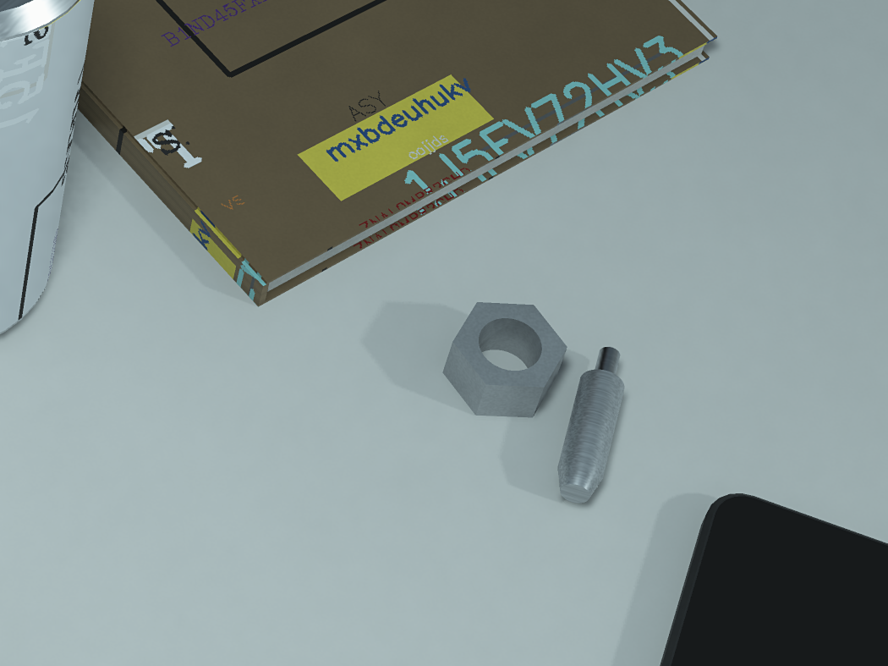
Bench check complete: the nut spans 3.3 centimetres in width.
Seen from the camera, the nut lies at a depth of 101.5 centimetres.
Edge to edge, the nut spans 3.3 centimetres.
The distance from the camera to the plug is 99.2 centimetres.
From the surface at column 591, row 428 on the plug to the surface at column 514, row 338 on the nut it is 4.3 centimetres.
